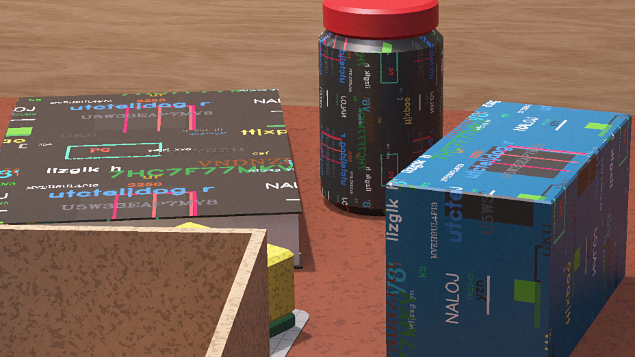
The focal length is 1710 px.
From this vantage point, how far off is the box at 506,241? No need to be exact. ~64 centimetres
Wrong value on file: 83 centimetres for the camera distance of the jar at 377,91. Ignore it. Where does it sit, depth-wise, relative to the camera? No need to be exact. ~81 centimetres
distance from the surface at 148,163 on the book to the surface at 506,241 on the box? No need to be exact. ~25 centimetres
